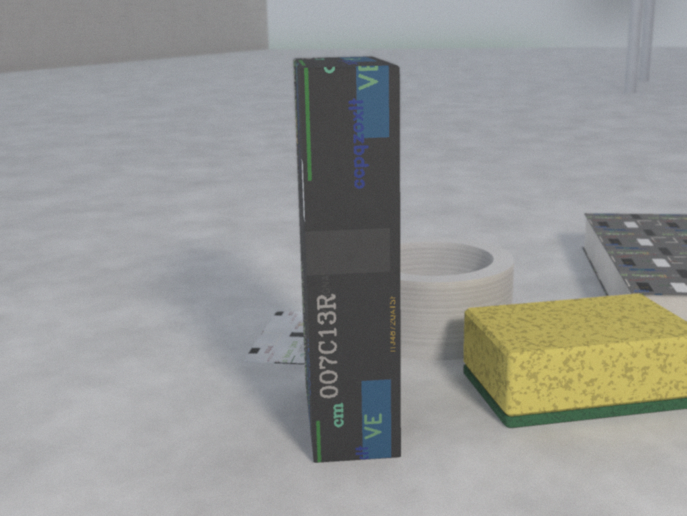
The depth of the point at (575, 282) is 62 centimetres.
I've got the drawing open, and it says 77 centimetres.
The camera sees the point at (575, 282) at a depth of 77 centimetres.
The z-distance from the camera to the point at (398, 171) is 42 centimetres.
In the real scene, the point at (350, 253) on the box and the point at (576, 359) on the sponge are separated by 16 centimetres, point to point.
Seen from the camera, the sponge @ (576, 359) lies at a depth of 50 centimetres.
